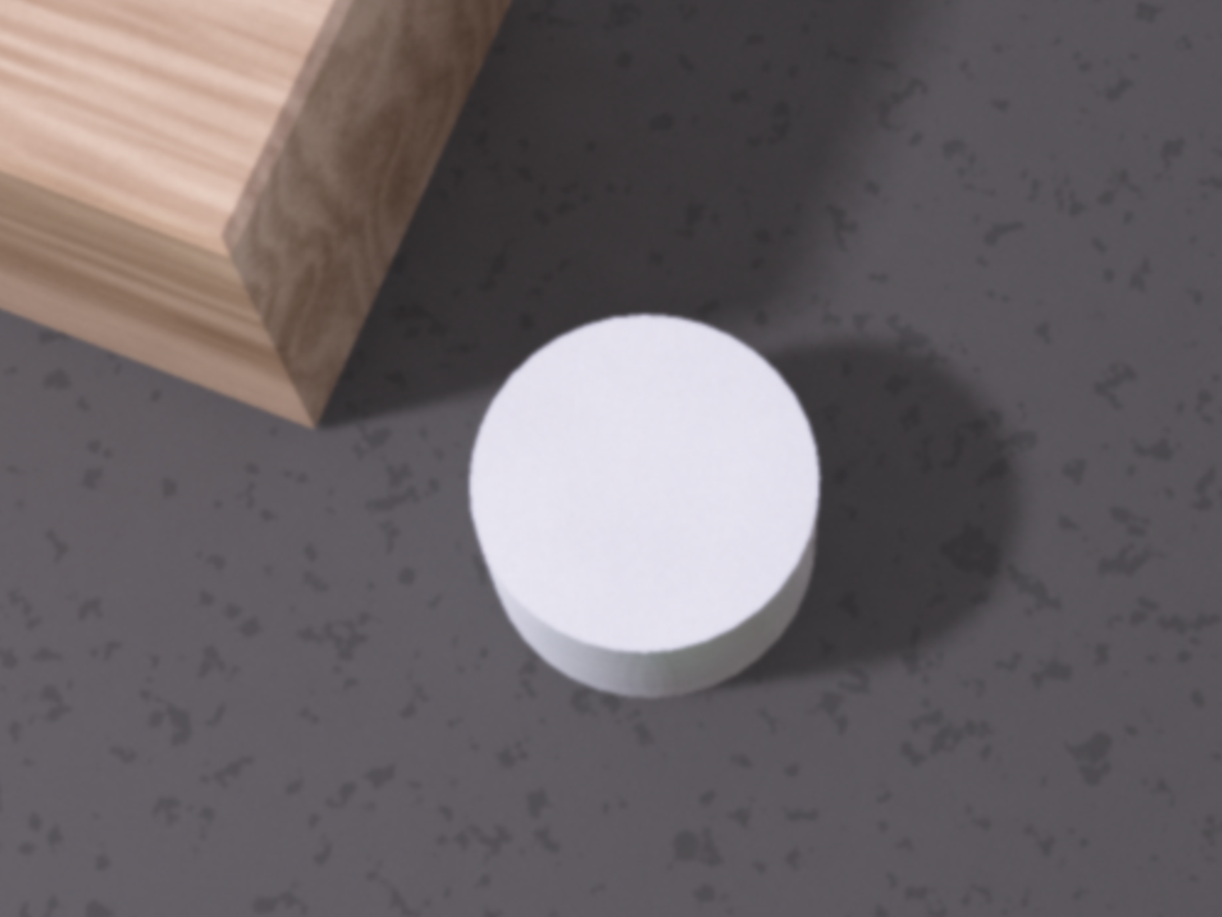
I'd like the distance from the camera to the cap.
12.6 inches.
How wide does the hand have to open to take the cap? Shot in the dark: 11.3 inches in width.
1.4 inches.
